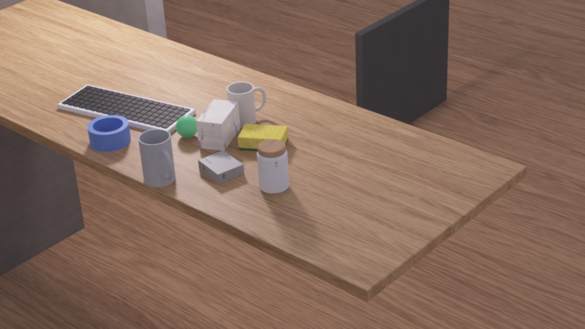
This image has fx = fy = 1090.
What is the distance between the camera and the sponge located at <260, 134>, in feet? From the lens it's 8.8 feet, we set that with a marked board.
8.8 feet, going by the figure you gave.
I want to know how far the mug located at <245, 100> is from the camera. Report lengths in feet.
The camera is 9 feet from the mug located at <245, 100>.
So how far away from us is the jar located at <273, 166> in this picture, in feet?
8.1 feet from the camera.
